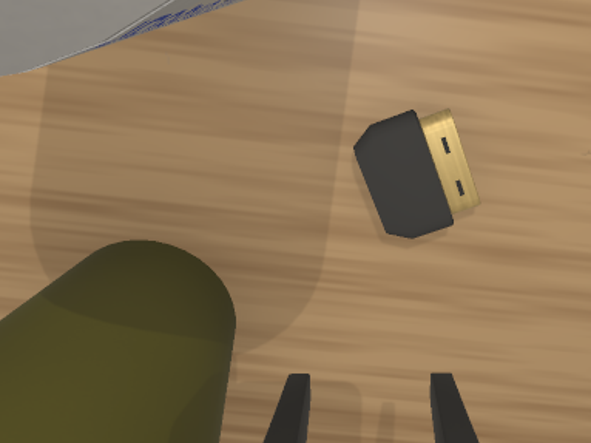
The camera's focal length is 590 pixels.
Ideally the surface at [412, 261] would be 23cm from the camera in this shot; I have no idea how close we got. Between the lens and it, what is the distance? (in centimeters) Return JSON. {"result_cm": 17.2}
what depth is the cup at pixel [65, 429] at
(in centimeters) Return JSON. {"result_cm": 10.2}
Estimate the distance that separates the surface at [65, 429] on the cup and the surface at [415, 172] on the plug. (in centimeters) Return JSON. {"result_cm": 9.5}
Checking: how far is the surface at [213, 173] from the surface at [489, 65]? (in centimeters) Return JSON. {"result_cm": 8}
